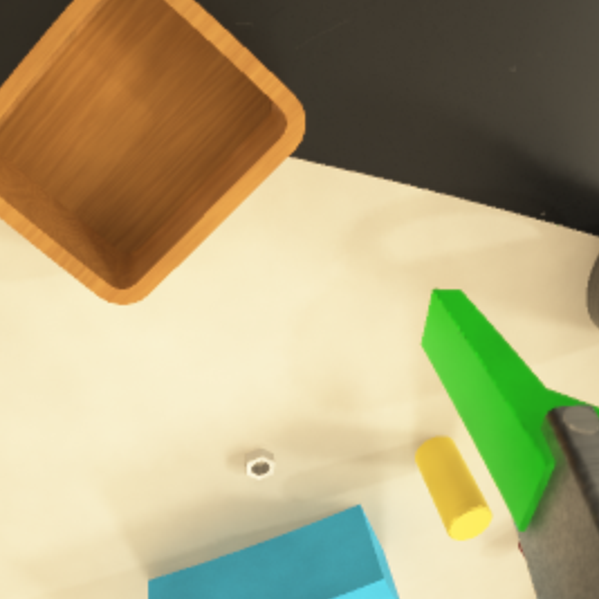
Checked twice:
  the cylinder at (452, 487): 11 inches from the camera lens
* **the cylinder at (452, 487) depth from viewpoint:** 11 inches
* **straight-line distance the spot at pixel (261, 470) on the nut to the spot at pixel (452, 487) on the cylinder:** 3.5 inches
